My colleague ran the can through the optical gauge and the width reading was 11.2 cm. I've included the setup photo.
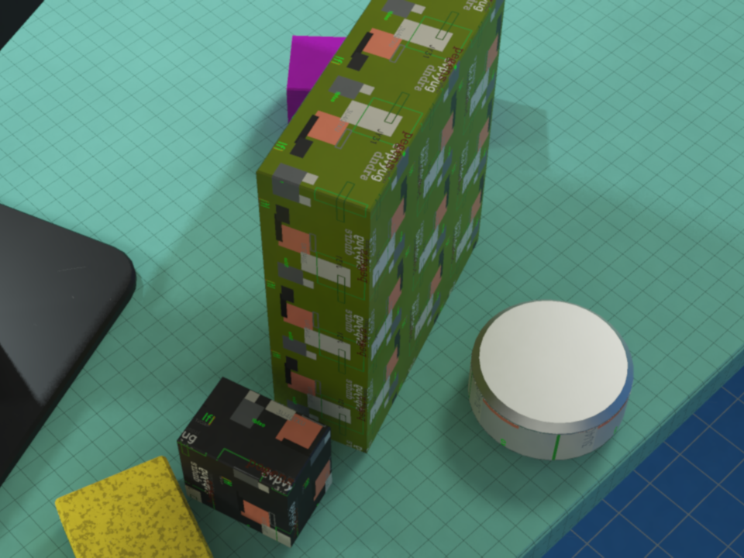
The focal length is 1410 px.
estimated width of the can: 11.2 cm
